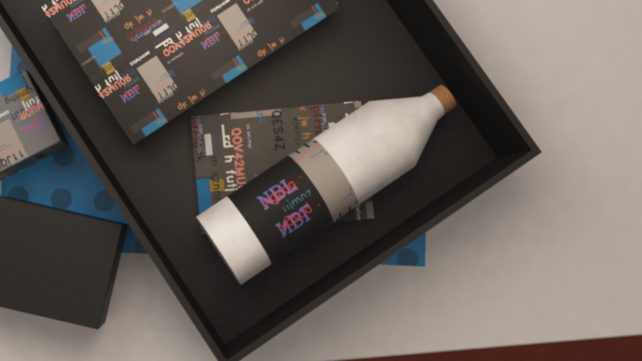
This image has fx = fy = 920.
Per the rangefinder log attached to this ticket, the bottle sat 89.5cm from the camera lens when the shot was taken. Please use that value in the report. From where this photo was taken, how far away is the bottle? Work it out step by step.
Depth ≈ 89.5 cm (given)
Answer: 89.5 cm
